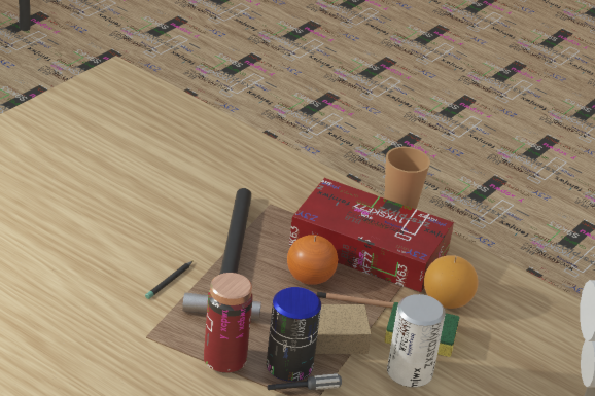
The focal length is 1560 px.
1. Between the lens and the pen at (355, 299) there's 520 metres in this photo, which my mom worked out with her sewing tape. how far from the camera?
It looks closer to 2.3 metres, so I'd double-check that 520 metres.
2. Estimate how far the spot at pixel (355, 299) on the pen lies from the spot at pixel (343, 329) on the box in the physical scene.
0.1 metres.
